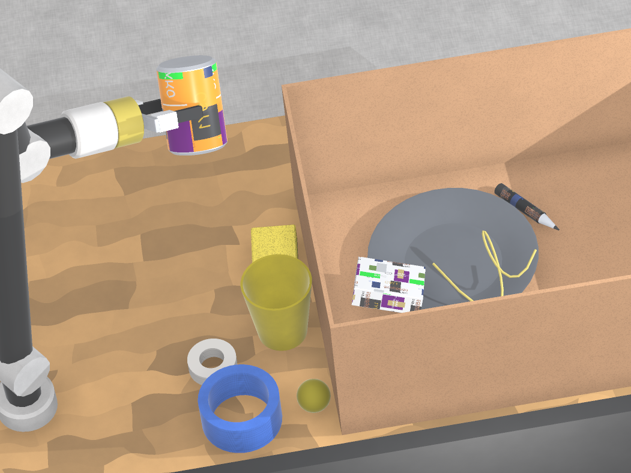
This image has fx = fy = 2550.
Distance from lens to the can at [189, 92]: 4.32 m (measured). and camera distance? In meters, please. Seen from the camera, the can at [189, 92] lies at a depth of 4.32 m.
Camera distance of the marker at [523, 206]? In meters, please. In camera coordinates, the marker at [523, 206] has a depth of 4.71 m.
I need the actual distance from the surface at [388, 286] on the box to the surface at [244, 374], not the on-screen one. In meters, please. A string stretched from the surface at [388, 286] on the box to the surface at [244, 374] would measure 0.31 m.
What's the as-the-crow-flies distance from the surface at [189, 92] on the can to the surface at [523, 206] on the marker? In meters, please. In the real scene, the surface at [189, 92] on the can and the surface at [523, 206] on the marker are separated by 0.74 m, point to point.
